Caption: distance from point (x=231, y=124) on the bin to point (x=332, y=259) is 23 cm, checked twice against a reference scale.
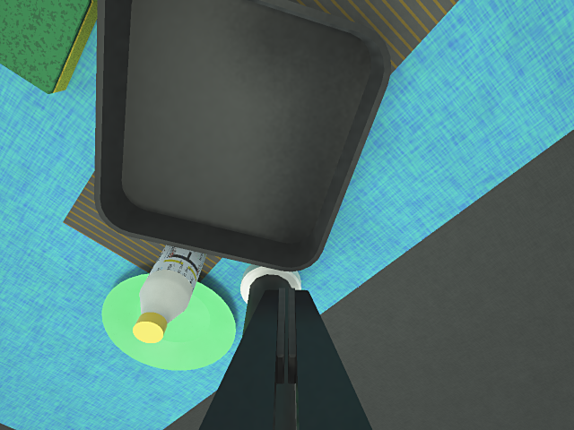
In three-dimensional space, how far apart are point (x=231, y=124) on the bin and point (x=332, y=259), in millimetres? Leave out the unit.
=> 230
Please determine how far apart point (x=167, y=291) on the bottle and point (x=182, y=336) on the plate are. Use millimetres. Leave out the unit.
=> 232
